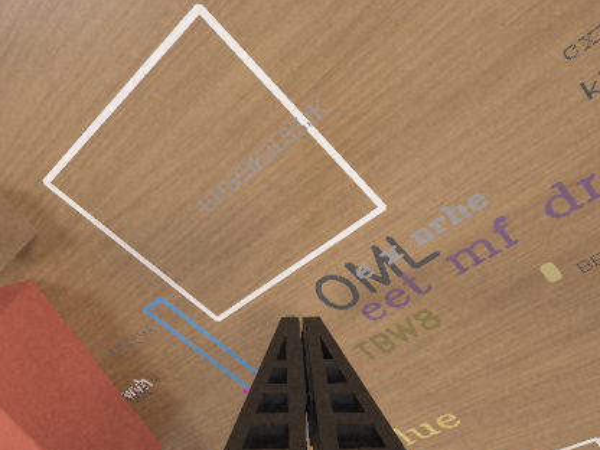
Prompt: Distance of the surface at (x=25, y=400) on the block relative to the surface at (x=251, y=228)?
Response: 100 millimeters or so.

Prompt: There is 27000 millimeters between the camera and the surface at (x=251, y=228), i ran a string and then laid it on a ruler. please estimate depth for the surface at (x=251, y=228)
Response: That 27000 millimeters doesn't fit this picture. I'd estimate 153 millimeters.

